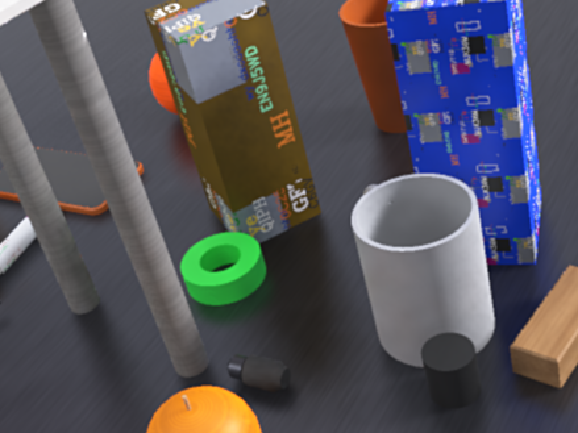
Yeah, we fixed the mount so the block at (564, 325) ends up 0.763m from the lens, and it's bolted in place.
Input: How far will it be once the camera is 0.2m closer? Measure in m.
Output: It works out to 0.563m.
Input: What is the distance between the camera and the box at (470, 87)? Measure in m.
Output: It's 0.773m away.
